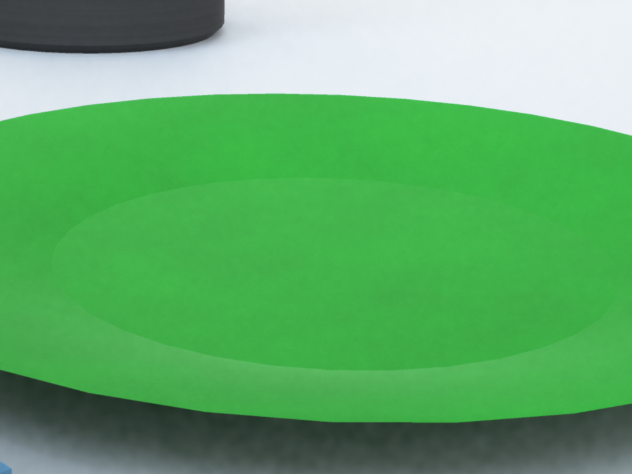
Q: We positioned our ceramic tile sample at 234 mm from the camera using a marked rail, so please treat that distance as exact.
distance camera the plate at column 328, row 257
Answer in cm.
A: 35 centimetres
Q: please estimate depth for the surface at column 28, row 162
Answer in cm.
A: 39 centimetres
